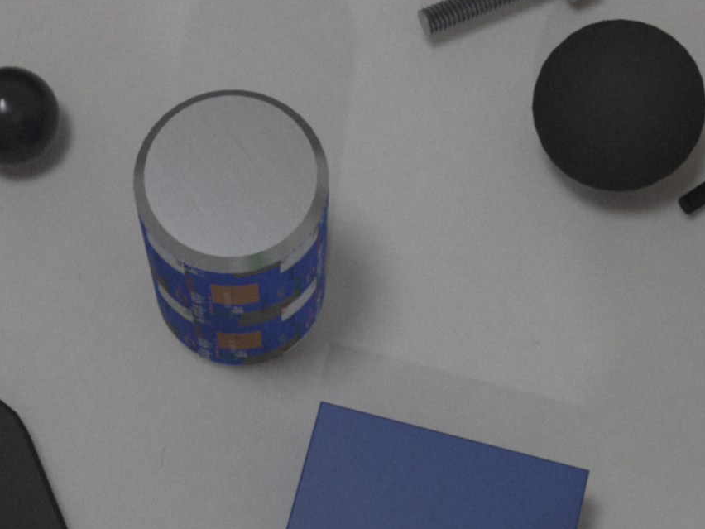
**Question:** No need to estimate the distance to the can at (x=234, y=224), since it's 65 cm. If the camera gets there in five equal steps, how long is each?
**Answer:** 13 cm.

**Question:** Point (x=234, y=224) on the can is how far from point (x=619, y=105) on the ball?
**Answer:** Around 16.6 cm.

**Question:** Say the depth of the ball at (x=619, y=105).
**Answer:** Around 73.1 cm.

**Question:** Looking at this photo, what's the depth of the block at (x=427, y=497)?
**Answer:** Around 70.3 cm.

